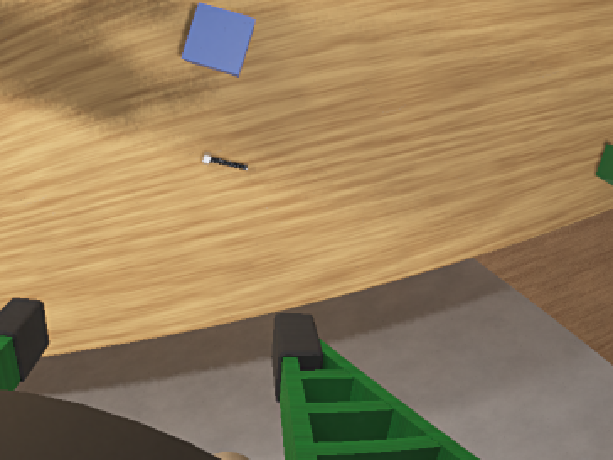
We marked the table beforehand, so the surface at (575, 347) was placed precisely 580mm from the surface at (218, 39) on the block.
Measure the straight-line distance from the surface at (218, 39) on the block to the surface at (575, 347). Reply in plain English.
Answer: The answer is 580mm.
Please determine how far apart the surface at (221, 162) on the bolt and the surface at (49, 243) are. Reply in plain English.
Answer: 142mm
